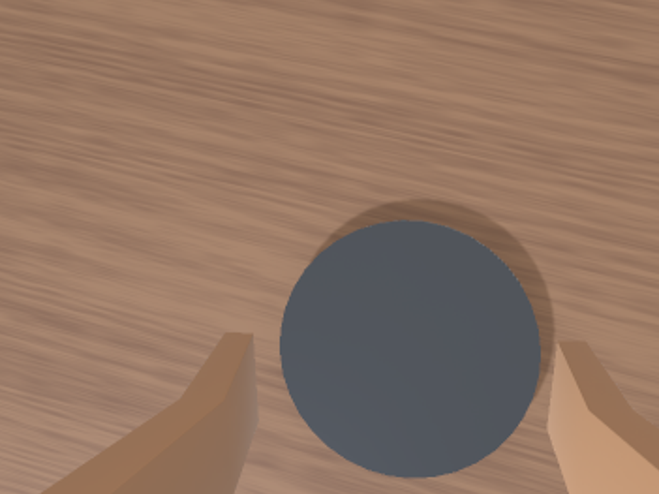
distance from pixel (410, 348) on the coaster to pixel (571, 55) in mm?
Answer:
107 mm
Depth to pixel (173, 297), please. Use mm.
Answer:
240 mm
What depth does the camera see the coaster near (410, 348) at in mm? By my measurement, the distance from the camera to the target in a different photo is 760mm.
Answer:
218 mm
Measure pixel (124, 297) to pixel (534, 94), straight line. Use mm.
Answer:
158 mm
